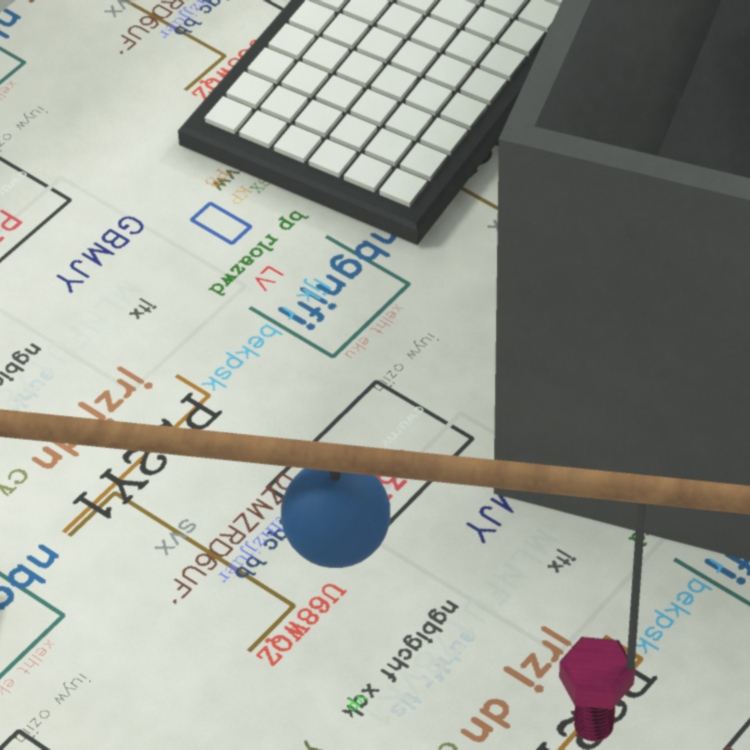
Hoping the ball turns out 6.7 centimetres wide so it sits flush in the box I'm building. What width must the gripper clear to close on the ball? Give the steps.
Distance ≈ 120.7 cm
Opposite edges: (280, 514), (388, 525)
Size in pixels = √((388 - 280)² + (525 - 514)²) = 109 px
Focal length ≈ 3370 px
Real size = distance × size in pixels / focal length = 120.7 × 109 / 3370 = 3.9 cm
